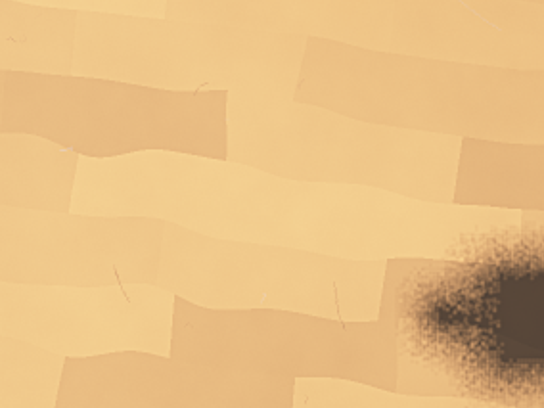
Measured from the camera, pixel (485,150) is 330 millimetres away.
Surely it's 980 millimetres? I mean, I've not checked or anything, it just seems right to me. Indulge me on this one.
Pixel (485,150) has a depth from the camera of 330 millimetres.
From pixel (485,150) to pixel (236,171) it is 113 millimetres.
